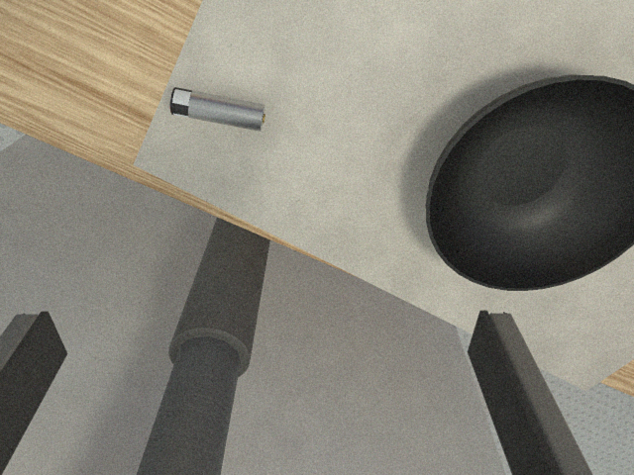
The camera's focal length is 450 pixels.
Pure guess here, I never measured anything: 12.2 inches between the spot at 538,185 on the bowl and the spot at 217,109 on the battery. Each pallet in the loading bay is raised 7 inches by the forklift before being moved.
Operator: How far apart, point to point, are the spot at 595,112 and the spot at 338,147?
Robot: approx 7.8 inches
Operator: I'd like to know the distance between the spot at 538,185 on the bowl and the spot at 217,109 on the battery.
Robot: It comes to 11 inches.
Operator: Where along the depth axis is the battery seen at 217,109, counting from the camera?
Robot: Roughly 13.6 inches.
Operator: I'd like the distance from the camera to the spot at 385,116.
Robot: Somewhere near 14.5 inches.
